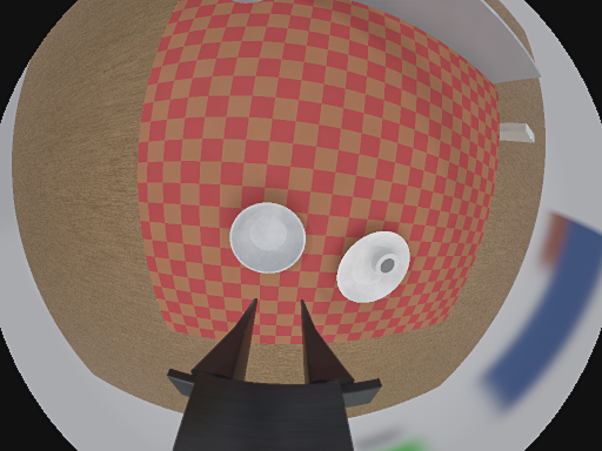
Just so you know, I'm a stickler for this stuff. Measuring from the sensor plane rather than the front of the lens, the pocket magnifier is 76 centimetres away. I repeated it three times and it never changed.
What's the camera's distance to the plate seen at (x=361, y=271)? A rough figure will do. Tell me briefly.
36 centimetres.
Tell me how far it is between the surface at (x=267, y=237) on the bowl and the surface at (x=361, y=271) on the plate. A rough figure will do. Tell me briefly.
About 19 centimetres apart.
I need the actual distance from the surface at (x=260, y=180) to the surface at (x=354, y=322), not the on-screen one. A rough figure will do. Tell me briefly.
Looks like 37 centimetres.
